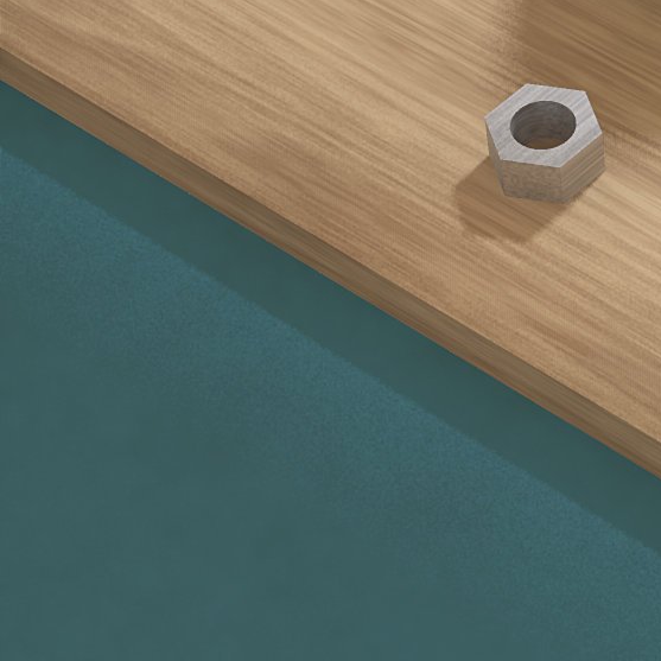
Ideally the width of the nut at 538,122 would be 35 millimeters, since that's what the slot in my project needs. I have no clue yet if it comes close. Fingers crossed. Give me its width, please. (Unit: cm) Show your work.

Depth ≈ 79.8 cm
Endpoints: (492, 163), (597, 124)
Size in the image = √((597 − 492)² + (163 − 124)²) = 112 px
Focal length ≈ 3300 px
True size = depth × size in the image ÷ focal length = 79.8 × 112 ÷ 3300 = 2.7 cm
